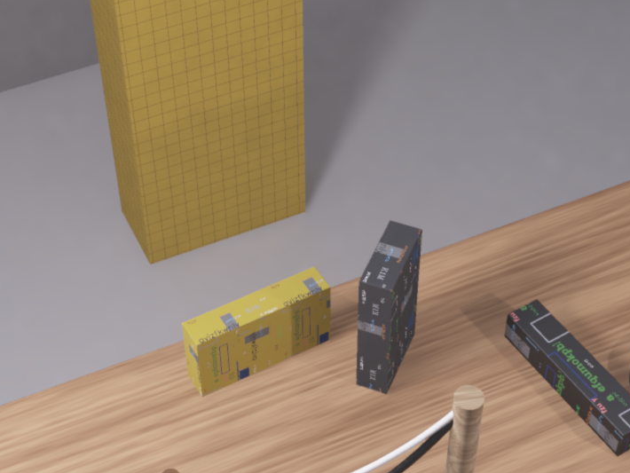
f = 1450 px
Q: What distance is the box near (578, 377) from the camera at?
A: Approx. 62.1 inches.
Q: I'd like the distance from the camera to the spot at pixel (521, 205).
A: Approx. 123.4 inches.
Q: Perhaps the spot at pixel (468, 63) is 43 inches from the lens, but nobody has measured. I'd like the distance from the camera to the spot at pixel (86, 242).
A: Approx. 120.7 inches.
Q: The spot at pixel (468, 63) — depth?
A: Approx. 136.1 inches.
